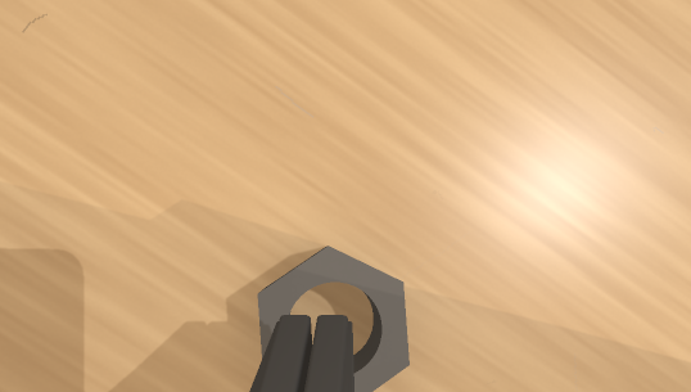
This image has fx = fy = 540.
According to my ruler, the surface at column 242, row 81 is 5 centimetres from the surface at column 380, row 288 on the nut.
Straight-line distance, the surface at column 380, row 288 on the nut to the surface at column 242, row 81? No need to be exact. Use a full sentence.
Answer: A straight line from the surface at column 380, row 288 on the nut to the surface at column 242, row 81 would be 5 centimetres long.
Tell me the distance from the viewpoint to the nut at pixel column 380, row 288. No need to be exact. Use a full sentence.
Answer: The distance between the lens and the nut at pixel column 380, row 288 is 9 centimetres.
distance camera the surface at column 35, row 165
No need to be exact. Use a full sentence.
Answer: The z-distance from the camera to the surface at column 35, row 165 is 11 centimetres.
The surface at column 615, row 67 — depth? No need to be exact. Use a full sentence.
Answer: In camera coordinates, the surface at column 615, row 67 has a depth of 12 centimetres.
